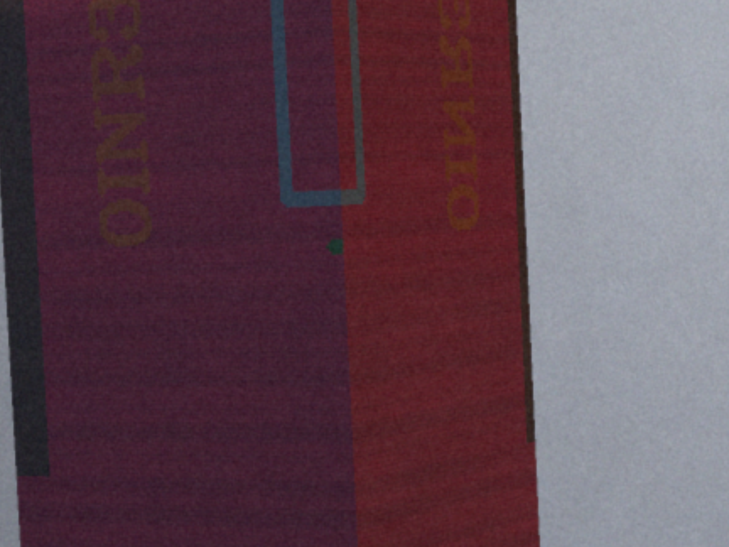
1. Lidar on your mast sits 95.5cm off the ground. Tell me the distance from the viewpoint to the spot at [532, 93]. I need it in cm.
275.1cm.
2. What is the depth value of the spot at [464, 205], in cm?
28.4cm.
